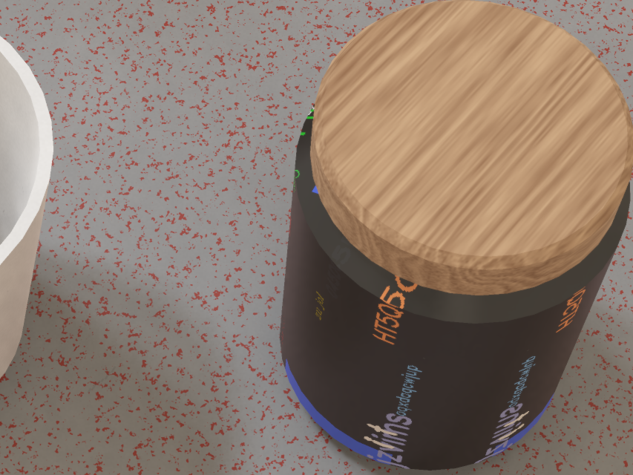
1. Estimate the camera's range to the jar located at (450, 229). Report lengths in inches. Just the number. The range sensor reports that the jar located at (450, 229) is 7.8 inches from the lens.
7.8
